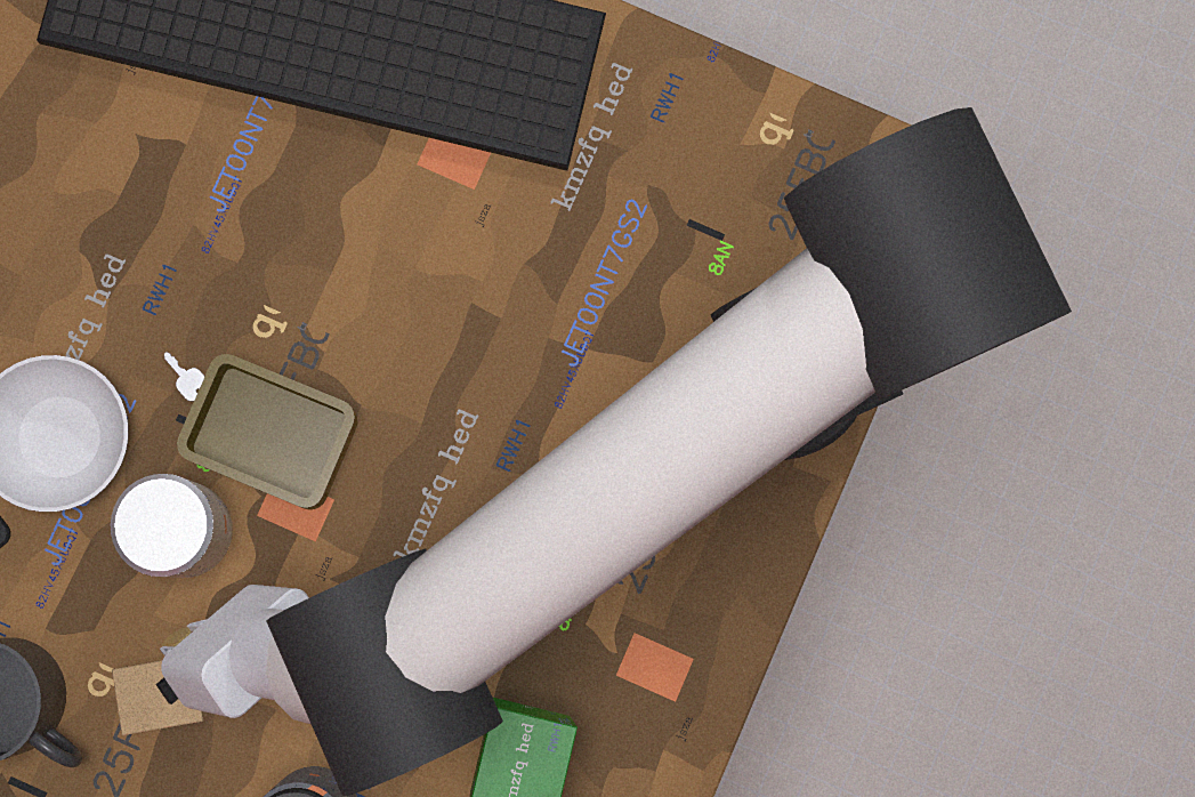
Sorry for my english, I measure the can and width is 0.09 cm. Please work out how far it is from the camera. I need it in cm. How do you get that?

0.09 cm can't be right, so I'll go by the picture.
Actual size: about 9.4 cm
Edges: (111, 525), (232, 525)
Apparent size = 232 - 111 = 121 px
Focal length: about 1850 px
Depth = focal length * actual size / apparent size = 1850 * 9.4 / 121 = 143.7 cm
